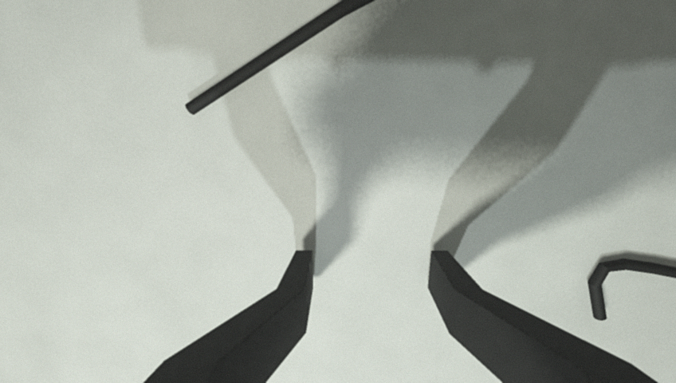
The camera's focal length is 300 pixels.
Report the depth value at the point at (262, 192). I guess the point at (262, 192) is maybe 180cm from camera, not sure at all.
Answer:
I'd estimate 10cm.
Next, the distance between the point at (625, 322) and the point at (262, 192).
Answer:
I'd say 13.6cm.
